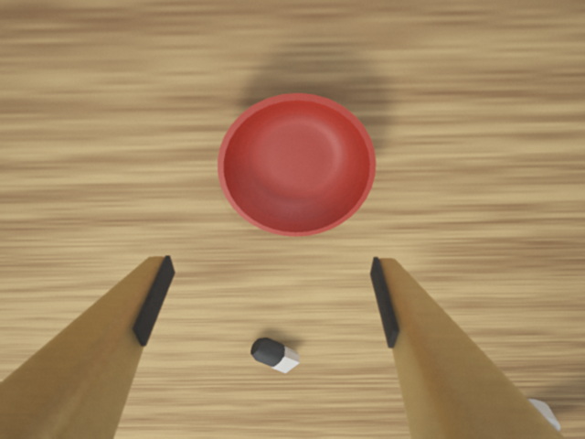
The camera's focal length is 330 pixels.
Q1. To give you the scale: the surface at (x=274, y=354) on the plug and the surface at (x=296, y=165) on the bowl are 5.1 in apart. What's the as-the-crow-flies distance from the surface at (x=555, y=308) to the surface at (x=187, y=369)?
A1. 9.8 in

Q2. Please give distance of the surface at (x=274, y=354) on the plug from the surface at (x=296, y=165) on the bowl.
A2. 5.1 in

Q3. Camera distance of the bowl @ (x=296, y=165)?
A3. 5.5 in

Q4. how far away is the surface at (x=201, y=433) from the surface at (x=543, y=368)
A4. 11.4 in

